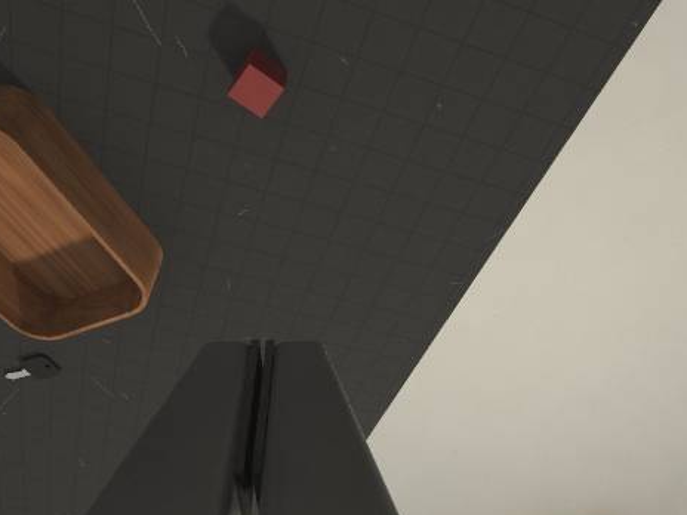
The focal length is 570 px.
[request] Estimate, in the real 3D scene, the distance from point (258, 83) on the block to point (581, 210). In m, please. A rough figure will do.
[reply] 1.22
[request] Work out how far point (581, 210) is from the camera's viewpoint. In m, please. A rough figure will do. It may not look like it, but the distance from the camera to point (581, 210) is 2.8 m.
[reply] 2.8
